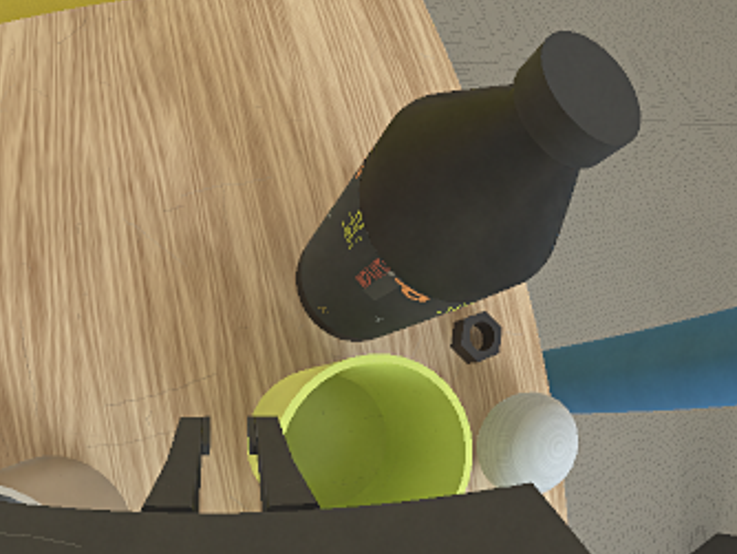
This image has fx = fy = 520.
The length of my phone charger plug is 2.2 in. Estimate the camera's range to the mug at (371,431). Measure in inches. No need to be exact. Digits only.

11

